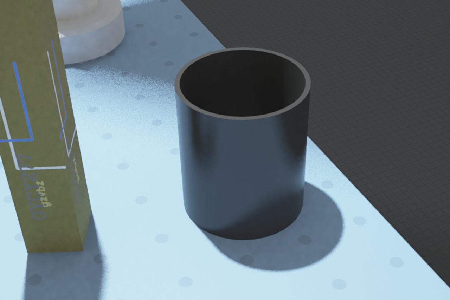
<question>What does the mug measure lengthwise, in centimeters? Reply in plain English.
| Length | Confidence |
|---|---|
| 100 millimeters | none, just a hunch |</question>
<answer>Around 12.5 cm long.</answer>
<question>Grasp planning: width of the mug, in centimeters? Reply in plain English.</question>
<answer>Probably around 7.9 cm.</answer>
